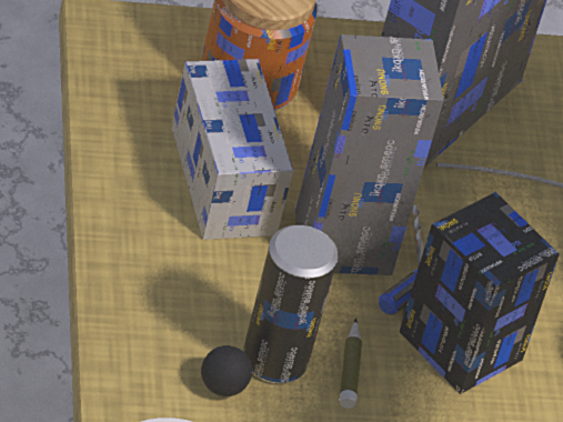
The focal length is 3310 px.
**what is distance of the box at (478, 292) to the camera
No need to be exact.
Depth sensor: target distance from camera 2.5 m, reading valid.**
2.5 m.

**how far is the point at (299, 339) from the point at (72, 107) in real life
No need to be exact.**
~0.3 m.

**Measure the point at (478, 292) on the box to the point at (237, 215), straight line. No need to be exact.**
~0.2 m.

